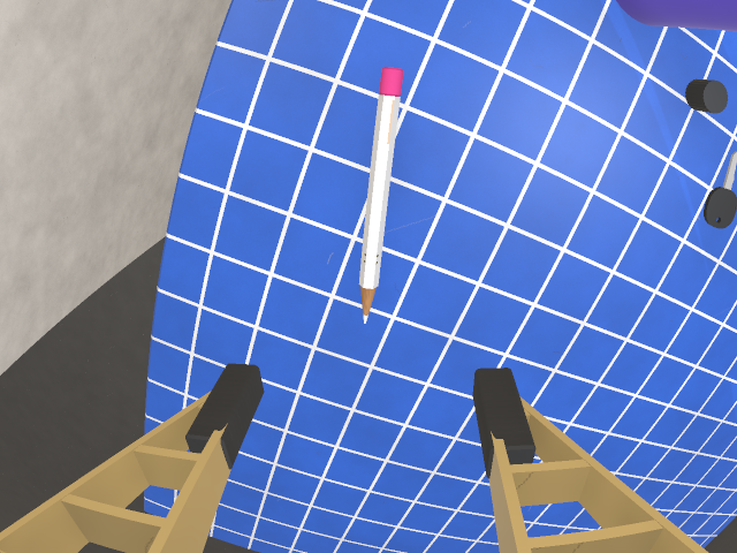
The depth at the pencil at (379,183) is 232 millimetres.
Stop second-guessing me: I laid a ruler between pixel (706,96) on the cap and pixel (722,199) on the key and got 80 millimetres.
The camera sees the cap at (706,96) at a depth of 206 millimetres.
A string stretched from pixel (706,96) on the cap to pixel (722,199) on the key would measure 80 millimetres.
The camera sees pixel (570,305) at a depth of 287 millimetres.
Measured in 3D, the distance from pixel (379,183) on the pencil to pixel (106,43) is 480 millimetres.
